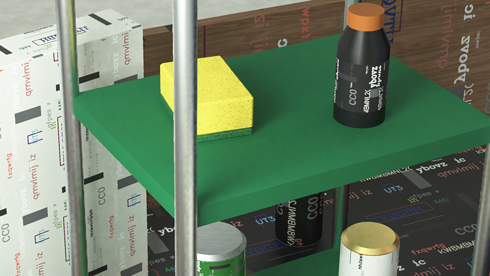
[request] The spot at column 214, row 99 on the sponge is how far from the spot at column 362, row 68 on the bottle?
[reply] A straight line from the spot at column 362, row 68 on the bottle to the spot at column 214, row 99 on the sponge would be 12.5cm long.
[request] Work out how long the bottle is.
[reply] The overall length of the bottle works out to 10.6cm.
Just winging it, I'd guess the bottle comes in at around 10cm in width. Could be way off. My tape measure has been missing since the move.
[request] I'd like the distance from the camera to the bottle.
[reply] The depth of the bottle is 101.9cm.
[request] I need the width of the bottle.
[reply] Width-wise, the bottle comes in at 4.4cm.
